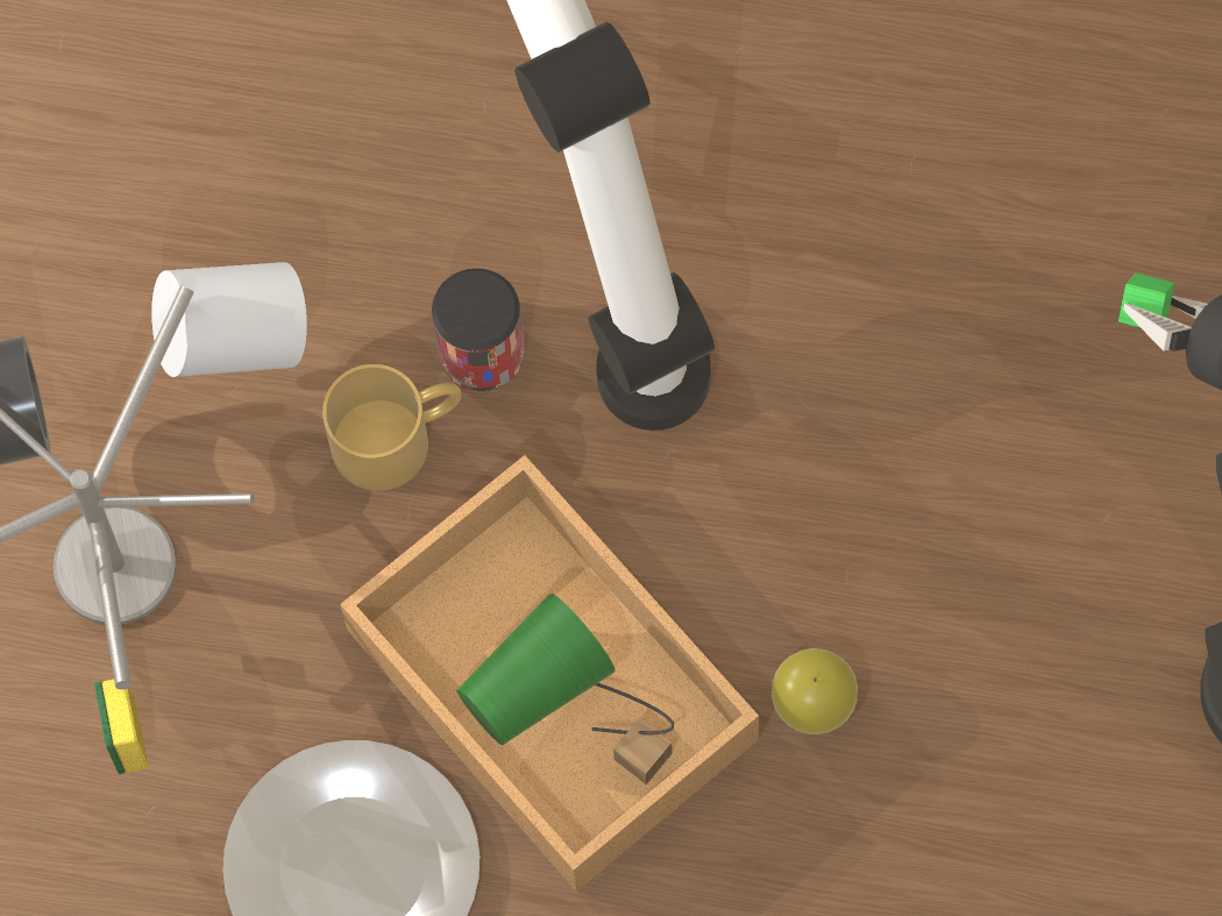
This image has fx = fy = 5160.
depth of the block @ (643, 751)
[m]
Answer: Its depth is about 4.28 m.
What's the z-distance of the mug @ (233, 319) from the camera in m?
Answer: 4.25 m from the camera.
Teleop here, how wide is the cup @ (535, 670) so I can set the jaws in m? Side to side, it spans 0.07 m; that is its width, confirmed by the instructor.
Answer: From what you told me, 0.07 m.
